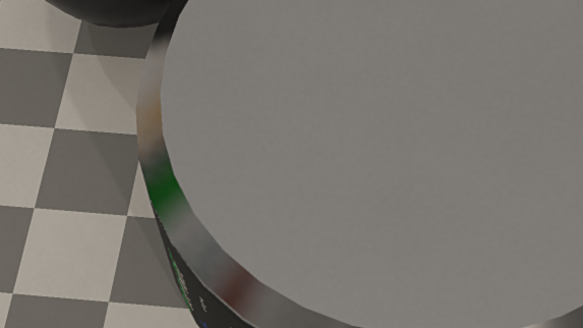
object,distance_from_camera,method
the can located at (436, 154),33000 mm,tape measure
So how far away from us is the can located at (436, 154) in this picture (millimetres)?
It looks closer to 183 mm, so I'd double-check that 33000 mm.
